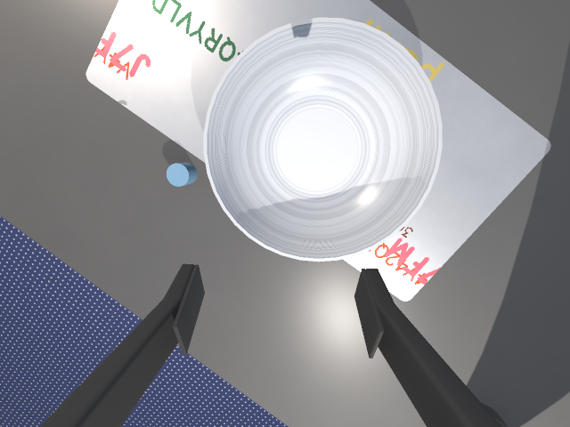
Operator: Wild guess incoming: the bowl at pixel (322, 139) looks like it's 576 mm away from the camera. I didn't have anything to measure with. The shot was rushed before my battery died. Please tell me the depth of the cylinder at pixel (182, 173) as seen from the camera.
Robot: 275 mm
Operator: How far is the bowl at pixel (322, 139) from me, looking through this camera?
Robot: 275 mm
